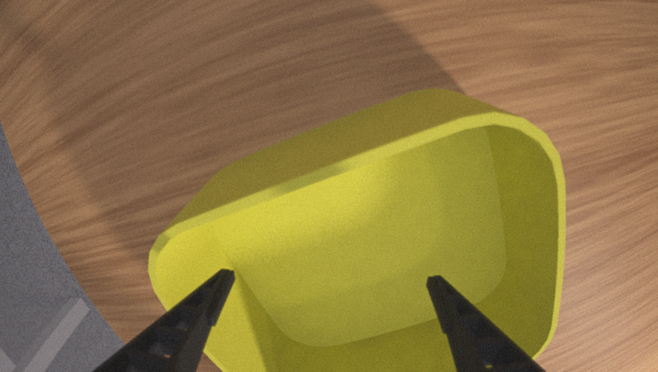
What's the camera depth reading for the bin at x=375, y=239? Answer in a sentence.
That's 16.4 centimeters.
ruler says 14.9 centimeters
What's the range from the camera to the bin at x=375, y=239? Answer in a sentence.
I'll go with the given 14.9 centimeters.
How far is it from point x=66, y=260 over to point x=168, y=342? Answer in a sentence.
It comes to 18.5 centimeters.
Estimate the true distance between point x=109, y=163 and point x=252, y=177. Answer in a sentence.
I get 10.2 centimeters.
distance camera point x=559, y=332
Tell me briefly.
18.4 centimeters.
